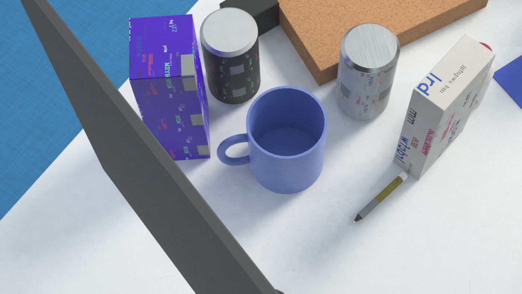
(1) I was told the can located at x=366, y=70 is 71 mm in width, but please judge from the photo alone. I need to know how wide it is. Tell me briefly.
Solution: roughly 64 mm
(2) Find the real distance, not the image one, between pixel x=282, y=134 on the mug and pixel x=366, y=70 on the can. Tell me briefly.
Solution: Roughly 150 mm.
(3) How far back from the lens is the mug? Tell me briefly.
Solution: Somewhere near 1023 mm.
